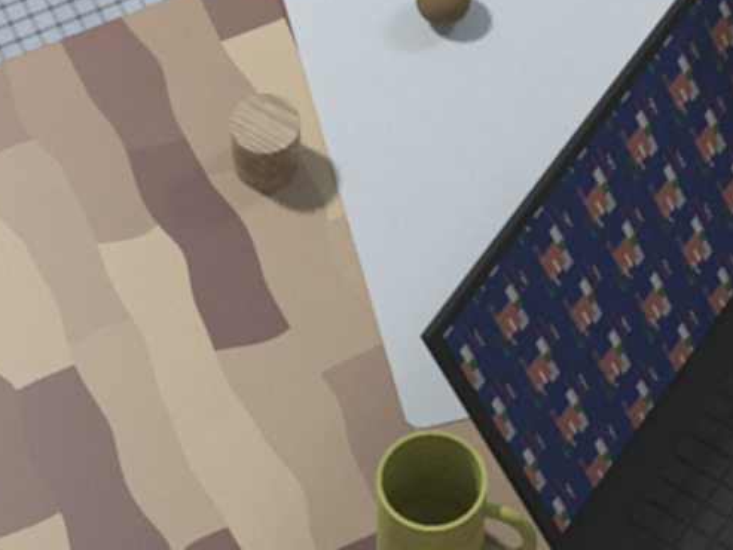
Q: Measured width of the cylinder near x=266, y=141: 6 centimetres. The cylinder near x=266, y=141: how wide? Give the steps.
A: Physical size ~ 6.0 cm (as stated)
Answer: 6.0 cm
